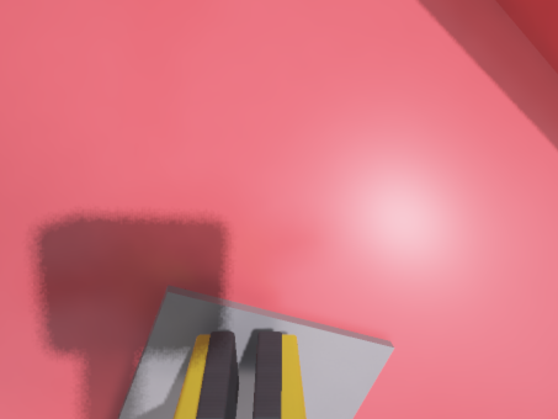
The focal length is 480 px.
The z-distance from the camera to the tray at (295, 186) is 11 centimeters.
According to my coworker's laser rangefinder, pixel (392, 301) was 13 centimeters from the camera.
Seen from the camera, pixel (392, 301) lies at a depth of 13 centimeters.
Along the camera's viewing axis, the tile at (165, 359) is 12 centimeters out.
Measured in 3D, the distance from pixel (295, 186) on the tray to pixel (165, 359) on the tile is 5 centimeters.
